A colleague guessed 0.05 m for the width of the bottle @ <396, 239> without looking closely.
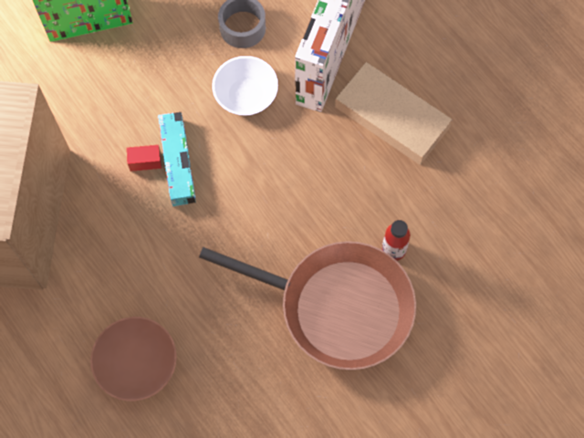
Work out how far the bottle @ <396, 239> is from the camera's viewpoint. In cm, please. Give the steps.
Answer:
Actual size ≈ 4.4 cm
Opposite edges: (384, 236), (408, 242)
Size in pixels = sqrt((408 - 384)^2 + (242 - 236)^2) = 25 px
Focal length ≈ 1110 px
Distance from the camera = focal length * actual size / size in pixels = 1110 * 4.4 / 25 = 195.4 cm
